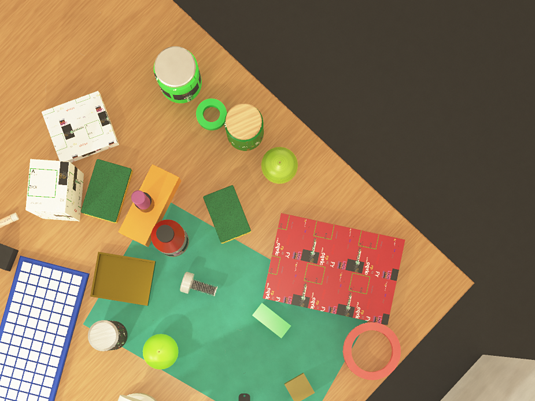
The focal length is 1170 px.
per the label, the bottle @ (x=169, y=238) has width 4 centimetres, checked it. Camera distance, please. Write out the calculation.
Real size ≈ 4.0 cm (as stated)
Edge pixels: (158, 249), (181, 227)
Size in pixels = √((181 − 158)² + (249 − 227)²) = 32 px
Distance from the camera = focal length × real size / size in pixels = 1170 × 4.0 / 32 = 146.2 cm
